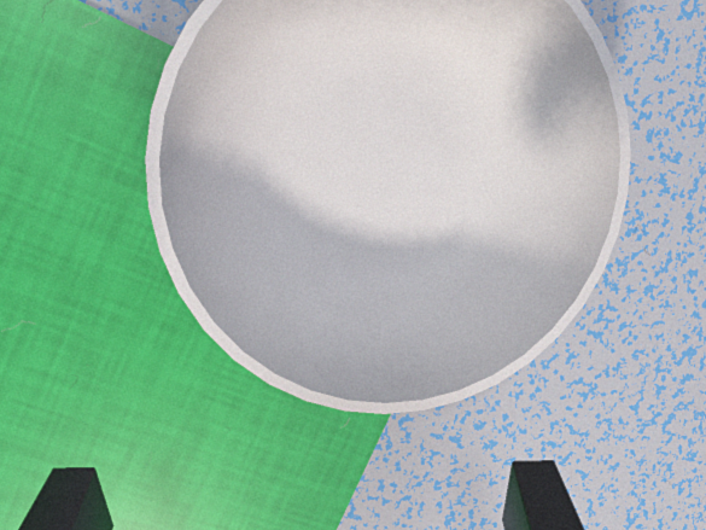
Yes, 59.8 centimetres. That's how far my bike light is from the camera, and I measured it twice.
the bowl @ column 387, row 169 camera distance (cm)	20.2
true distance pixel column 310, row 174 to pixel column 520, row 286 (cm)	7
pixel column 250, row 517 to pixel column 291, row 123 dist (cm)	12.5
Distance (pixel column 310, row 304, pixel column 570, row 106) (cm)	9.2
